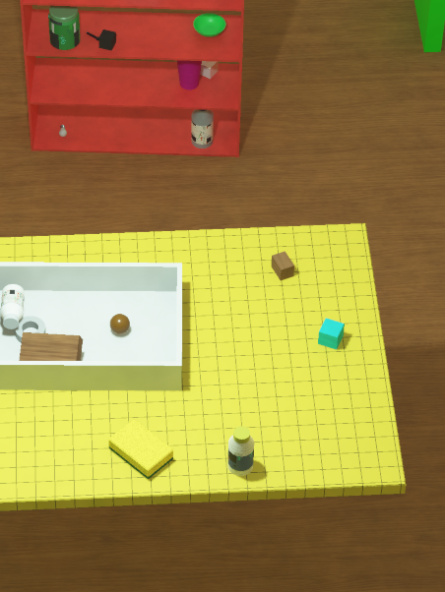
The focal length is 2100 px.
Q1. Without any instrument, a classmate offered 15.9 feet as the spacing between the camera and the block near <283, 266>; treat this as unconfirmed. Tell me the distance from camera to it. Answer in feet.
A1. The depth is 13.6 feet.

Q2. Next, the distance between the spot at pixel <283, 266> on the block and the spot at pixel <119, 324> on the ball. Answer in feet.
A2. roughly 1.2 feet

